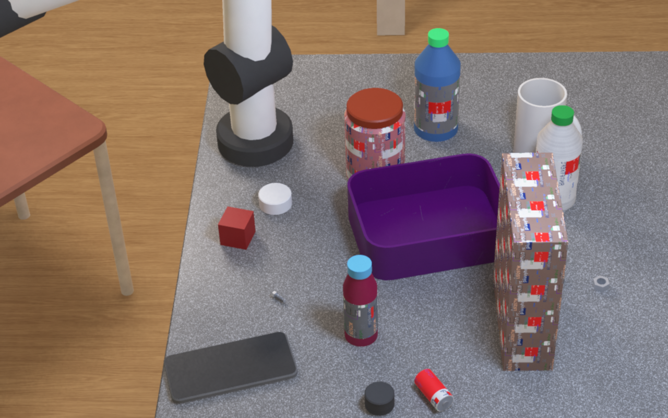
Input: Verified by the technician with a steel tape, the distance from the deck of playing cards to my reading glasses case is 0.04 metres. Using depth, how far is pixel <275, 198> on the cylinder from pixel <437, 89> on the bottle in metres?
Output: Roughly 0.29 metres.
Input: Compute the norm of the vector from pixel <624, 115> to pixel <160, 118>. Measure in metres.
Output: Roughly 1.64 metres.
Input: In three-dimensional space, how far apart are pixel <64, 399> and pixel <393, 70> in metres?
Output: Roughly 1.07 metres.
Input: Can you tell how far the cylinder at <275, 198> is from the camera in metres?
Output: Roughly 1.88 metres.
